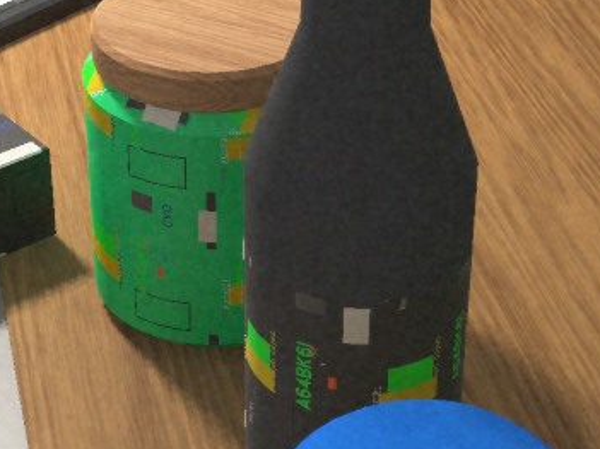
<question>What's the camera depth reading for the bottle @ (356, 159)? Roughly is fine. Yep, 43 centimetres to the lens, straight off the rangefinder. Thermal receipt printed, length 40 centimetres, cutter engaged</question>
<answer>43 centimetres</answer>
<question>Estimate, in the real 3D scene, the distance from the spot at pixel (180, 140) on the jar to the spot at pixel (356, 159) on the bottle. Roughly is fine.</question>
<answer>14 centimetres</answer>
